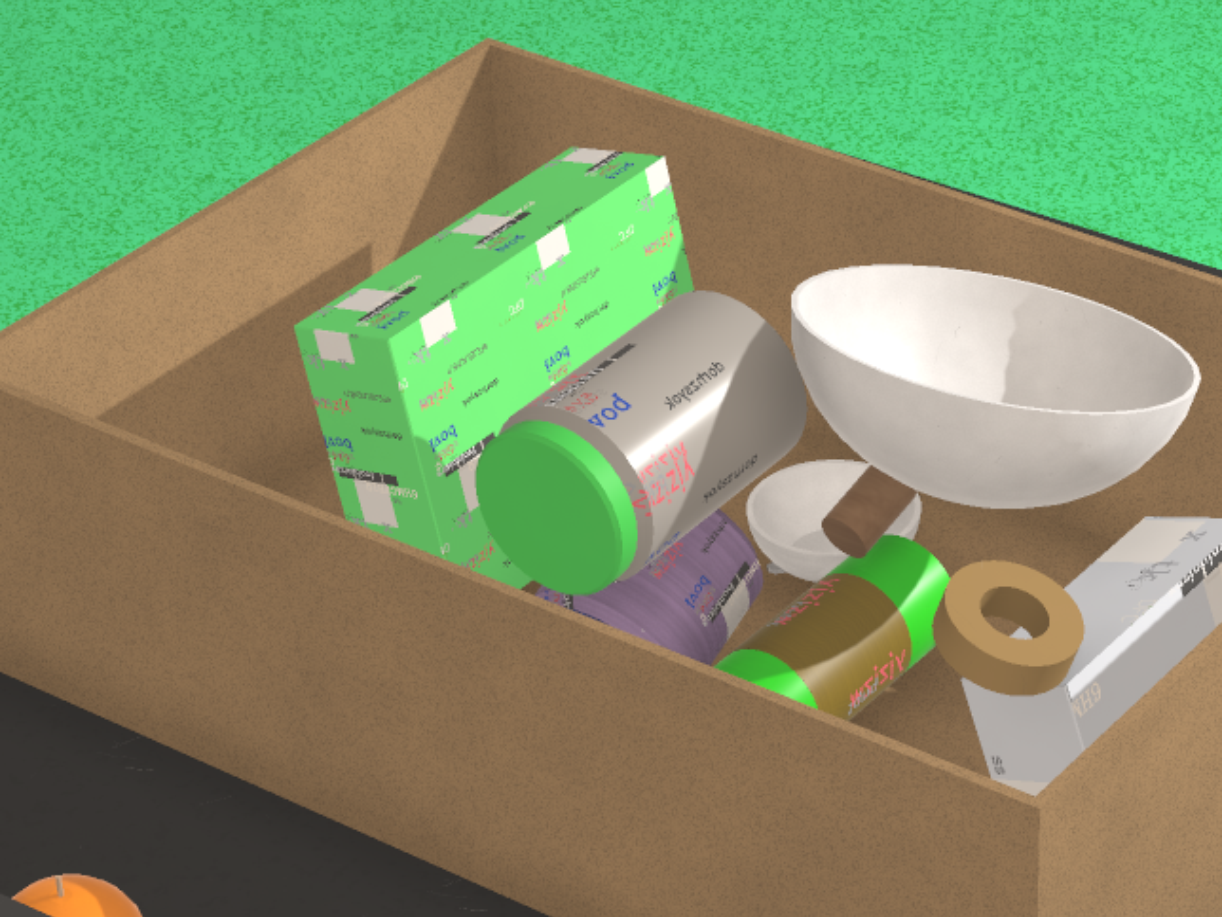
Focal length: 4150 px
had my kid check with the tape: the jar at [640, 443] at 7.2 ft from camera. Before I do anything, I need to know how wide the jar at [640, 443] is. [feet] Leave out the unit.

0.3

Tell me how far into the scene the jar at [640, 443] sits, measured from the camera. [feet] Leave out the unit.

7.2

